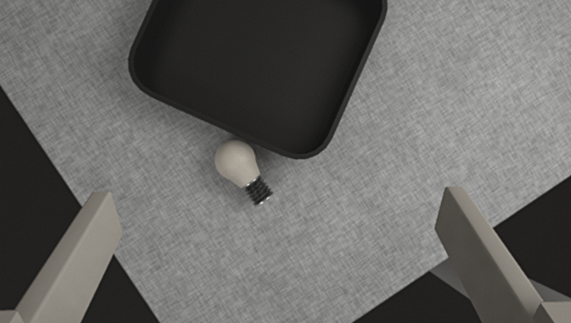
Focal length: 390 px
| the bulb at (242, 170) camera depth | 16 inches. |
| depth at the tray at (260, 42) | 17 inches. |
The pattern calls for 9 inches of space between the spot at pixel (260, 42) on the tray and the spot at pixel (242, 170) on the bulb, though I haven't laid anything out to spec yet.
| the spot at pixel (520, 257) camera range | 49 inches. |
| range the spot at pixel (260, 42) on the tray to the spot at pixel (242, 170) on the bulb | 6 inches. |
